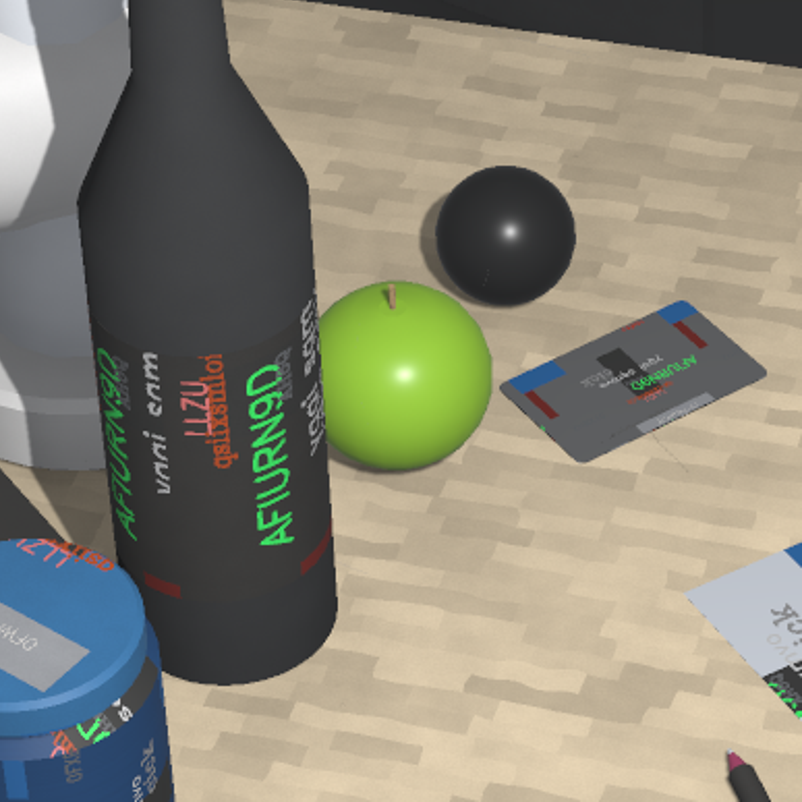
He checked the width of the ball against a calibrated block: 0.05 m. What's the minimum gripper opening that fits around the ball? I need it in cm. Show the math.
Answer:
True size ≈ 5.0 cm (from the question)
So the width is 5.0 cm.
